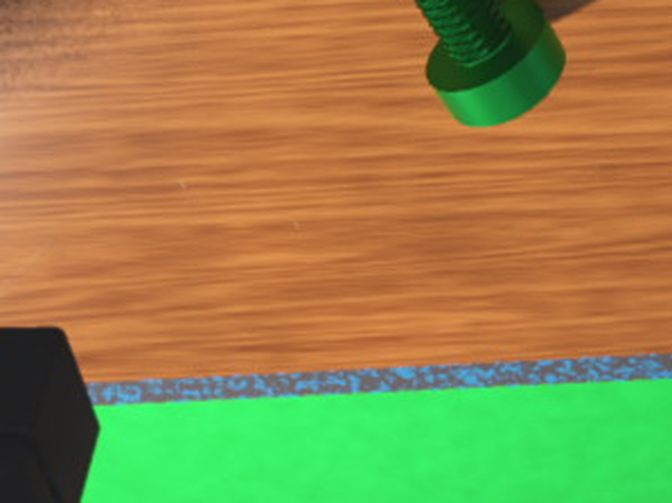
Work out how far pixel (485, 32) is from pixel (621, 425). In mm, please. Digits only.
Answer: 1803
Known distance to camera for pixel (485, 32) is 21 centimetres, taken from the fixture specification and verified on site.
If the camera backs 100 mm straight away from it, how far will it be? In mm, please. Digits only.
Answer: 310
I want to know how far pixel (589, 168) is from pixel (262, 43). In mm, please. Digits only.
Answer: 95
